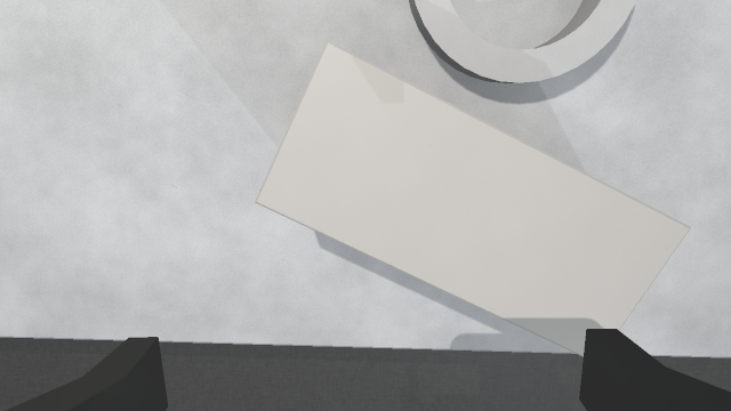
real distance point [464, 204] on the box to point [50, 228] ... 0.238 m.
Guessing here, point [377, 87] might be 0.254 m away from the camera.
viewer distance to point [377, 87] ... 0.166 m.
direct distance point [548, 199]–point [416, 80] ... 0.105 m.
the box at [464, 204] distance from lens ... 0.176 m.
